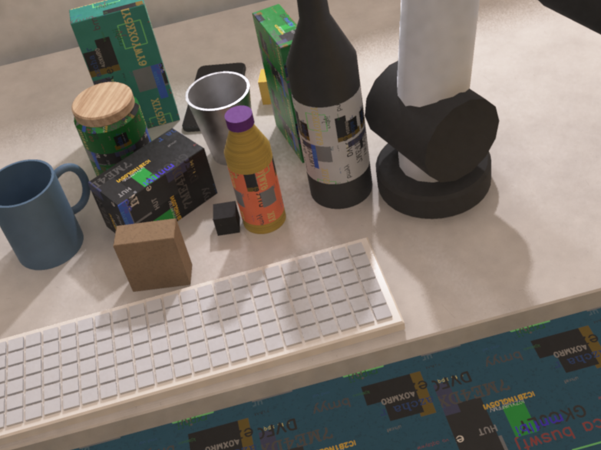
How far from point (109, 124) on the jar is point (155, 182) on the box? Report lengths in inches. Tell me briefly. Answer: roughly 4 inches
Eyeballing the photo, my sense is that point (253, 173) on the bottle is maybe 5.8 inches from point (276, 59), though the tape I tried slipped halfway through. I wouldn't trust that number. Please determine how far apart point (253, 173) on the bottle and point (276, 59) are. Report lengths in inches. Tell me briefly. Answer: 6.1 inches
